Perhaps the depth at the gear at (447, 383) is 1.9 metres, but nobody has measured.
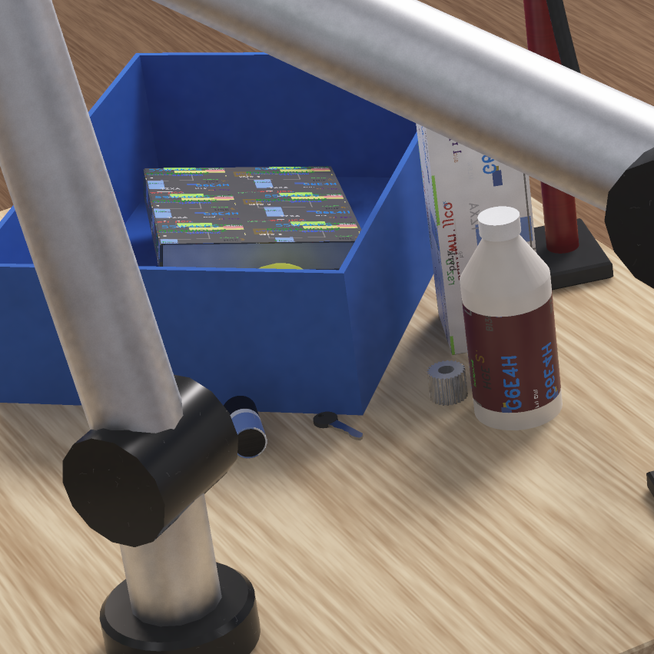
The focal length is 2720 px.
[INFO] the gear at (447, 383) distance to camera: 2 metres
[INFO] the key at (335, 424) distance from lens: 2 metres
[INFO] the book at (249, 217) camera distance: 2.2 metres
